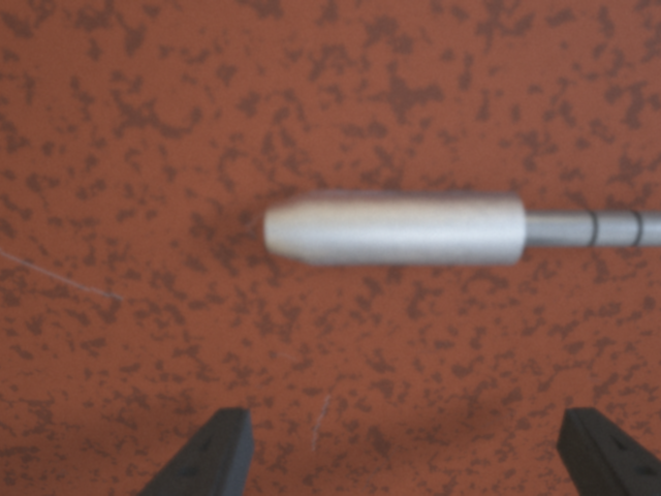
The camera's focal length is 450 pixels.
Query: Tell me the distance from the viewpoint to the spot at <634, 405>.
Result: Approximately 3.8in.
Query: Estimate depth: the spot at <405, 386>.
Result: Approximately 3.8in.
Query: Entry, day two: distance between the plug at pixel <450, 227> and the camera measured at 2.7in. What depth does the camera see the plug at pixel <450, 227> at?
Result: 2.7in.
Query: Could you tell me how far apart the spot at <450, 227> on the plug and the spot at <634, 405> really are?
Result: Approximately 2.7in.
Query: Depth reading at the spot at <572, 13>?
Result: Approximately 2.6in.
